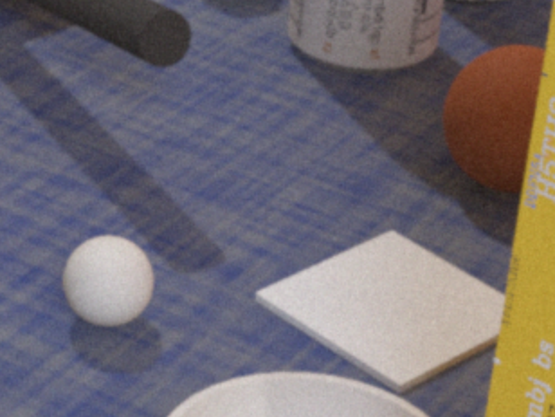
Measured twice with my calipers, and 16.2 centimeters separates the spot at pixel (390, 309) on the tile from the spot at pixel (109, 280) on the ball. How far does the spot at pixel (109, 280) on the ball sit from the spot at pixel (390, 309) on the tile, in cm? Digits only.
16.2
